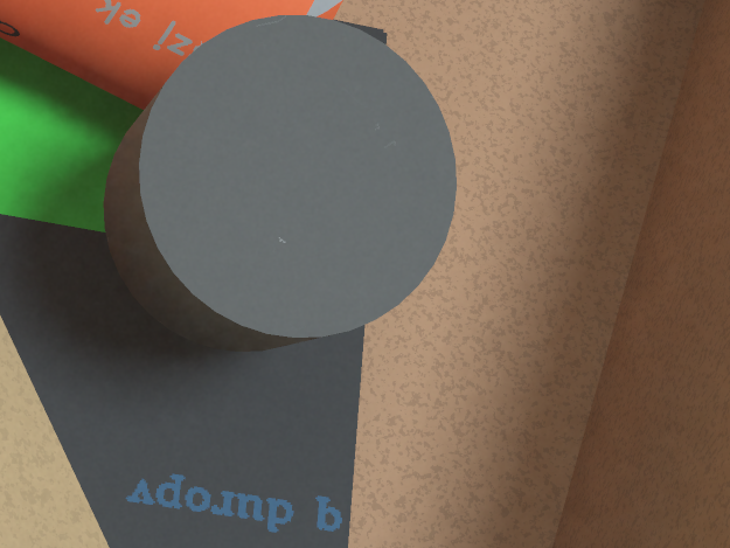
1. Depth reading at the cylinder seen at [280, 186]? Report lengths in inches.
10.5
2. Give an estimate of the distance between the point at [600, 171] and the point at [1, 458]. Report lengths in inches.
7.1
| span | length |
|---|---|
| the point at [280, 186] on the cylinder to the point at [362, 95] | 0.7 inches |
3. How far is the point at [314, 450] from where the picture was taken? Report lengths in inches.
12.8
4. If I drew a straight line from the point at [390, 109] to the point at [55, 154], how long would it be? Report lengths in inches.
3.7
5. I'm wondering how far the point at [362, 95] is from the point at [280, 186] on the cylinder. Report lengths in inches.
0.7
